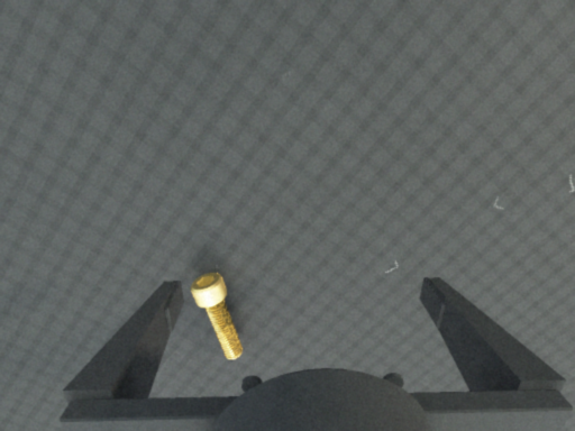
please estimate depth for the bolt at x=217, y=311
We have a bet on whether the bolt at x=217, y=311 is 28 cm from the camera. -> 19 cm
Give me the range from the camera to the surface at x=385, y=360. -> 23 cm
